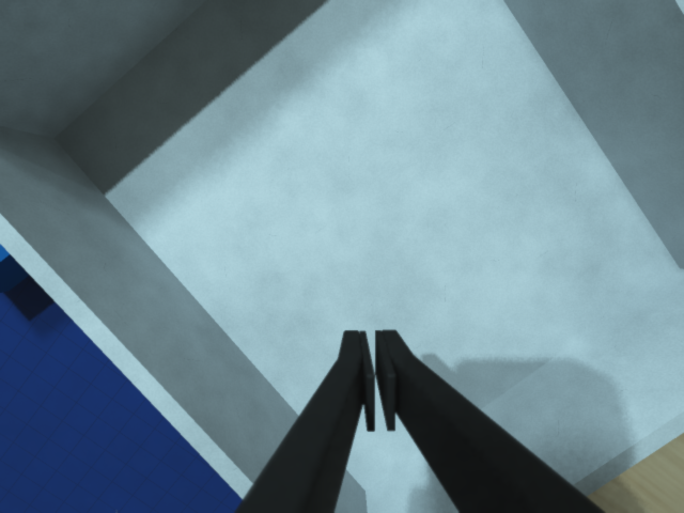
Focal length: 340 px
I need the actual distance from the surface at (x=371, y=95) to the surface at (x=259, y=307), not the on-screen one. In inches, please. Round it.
About 5 in.
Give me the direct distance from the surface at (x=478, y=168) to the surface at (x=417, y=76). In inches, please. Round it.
About 2 in.
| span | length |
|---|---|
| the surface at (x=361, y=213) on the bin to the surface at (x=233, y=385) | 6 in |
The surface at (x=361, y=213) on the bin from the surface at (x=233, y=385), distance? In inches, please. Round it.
6 in.
